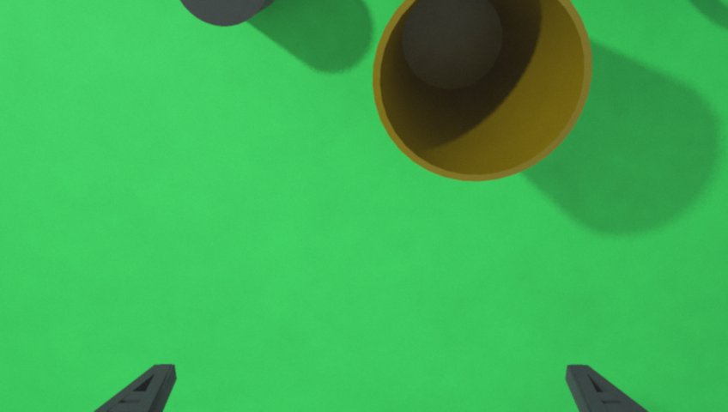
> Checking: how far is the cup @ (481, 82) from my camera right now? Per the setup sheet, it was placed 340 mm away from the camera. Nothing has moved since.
340 mm
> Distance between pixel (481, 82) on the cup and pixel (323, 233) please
127 mm
